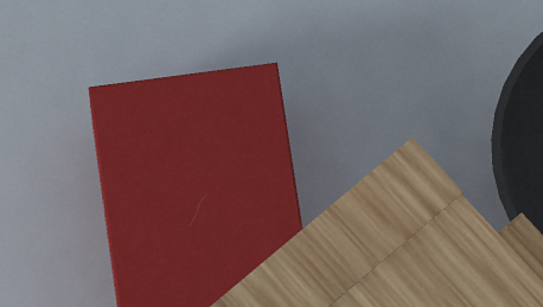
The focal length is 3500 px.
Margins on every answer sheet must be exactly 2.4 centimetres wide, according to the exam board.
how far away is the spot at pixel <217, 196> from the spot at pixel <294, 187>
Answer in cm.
2.5 centimetres
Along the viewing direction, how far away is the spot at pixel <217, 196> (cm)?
112.5 centimetres
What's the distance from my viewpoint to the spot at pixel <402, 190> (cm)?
74.1 centimetres
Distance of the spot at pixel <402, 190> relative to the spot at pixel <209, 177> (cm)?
38.9 centimetres
